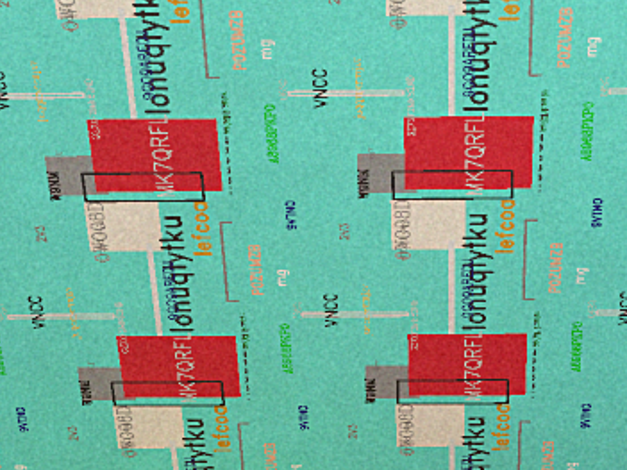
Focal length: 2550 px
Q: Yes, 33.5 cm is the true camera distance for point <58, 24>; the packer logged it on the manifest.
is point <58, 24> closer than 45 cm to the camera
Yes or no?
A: yes
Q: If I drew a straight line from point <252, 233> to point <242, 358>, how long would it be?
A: 2.6 cm
